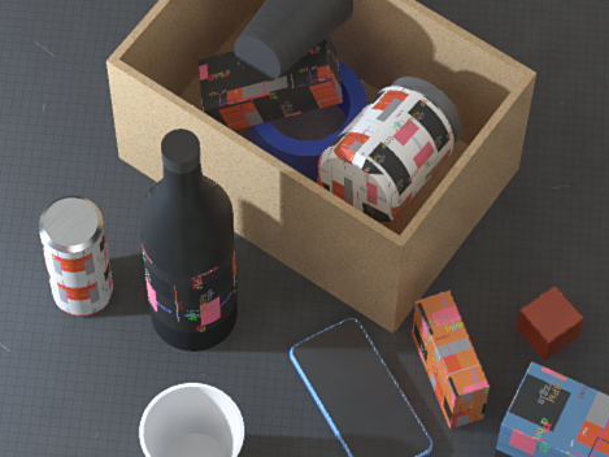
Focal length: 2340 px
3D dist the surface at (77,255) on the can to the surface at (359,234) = 0.8 ft
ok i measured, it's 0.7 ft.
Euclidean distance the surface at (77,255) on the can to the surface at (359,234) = 0.7 ft
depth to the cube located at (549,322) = 6 ft
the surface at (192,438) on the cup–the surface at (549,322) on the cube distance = 1 ft
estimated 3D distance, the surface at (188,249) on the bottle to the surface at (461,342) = 0.8 ft
